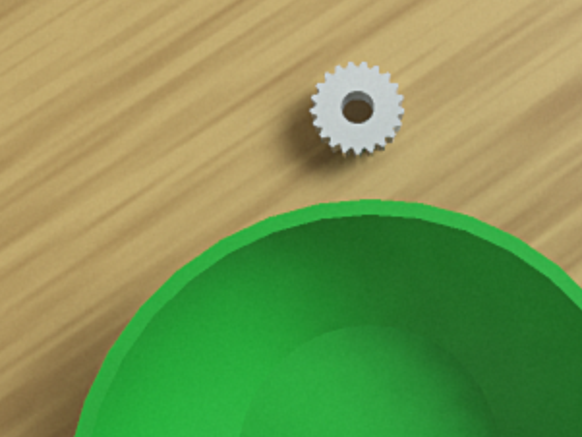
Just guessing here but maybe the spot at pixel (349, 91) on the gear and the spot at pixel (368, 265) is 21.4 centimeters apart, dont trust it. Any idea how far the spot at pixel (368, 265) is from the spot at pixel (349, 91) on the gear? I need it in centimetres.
Around 4 centimeters
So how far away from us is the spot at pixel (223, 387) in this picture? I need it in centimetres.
Around 17.9 centimeters
